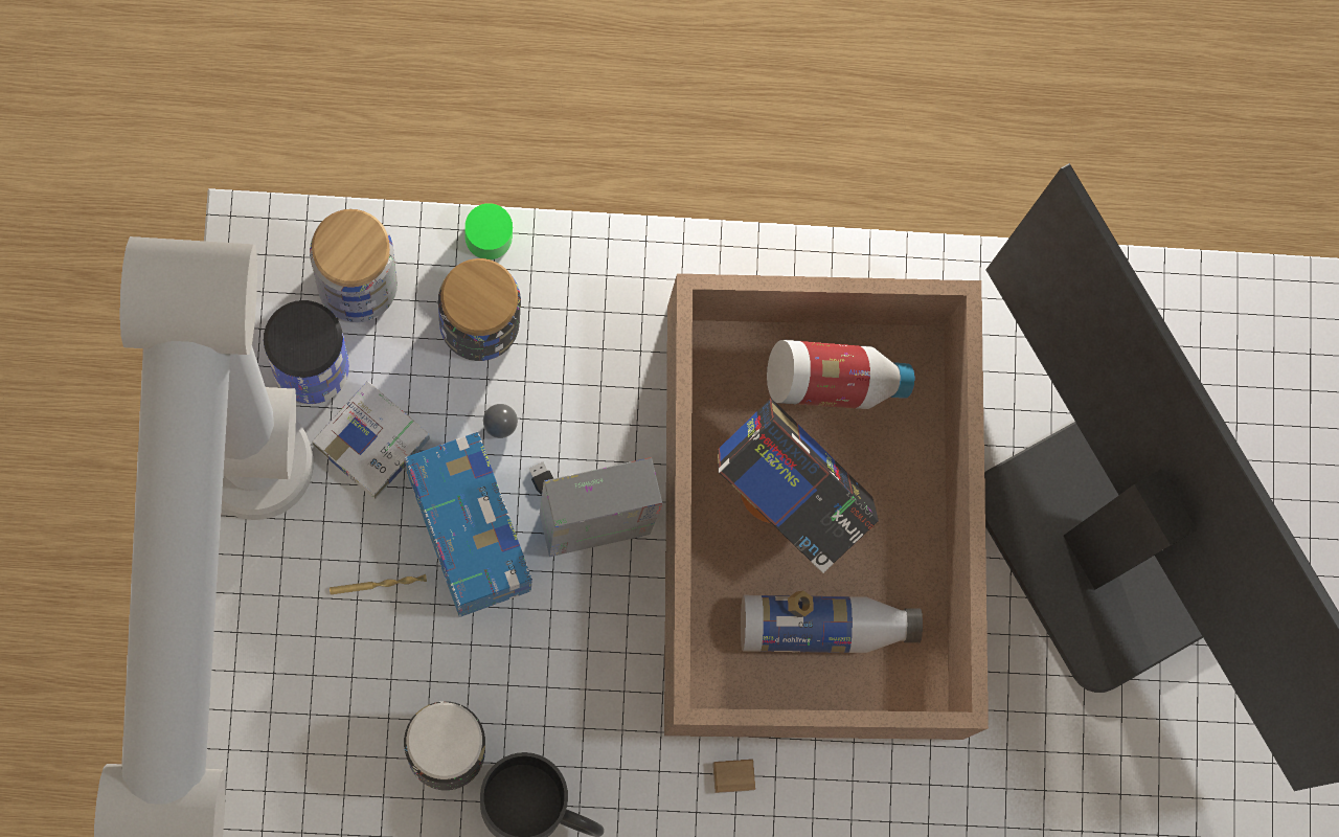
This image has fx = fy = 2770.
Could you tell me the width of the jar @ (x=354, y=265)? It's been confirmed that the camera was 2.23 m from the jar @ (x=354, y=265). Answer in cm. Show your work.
Distance = 223.0 cm (as stated)
Opposite edges: (313, 270), (394, 260)
Apparent span = √((394 − 313)² + (270 − 260)²) = 82 px
Real span = distance × apparent span ÷ focal length = 223.0 × 82 ÷ 2770 = 6.6 cm
